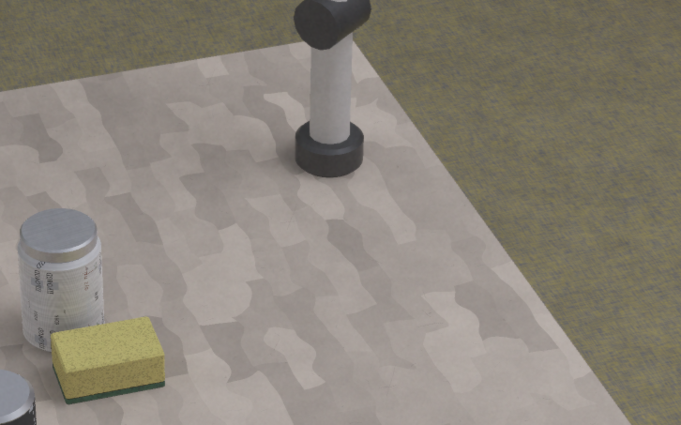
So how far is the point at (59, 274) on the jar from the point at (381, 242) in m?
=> ~0.37 m
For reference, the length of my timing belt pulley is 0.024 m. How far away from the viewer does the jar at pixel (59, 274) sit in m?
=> Somewhere near 2.12 m.
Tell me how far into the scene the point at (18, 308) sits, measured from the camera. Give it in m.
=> About 2.23 m.
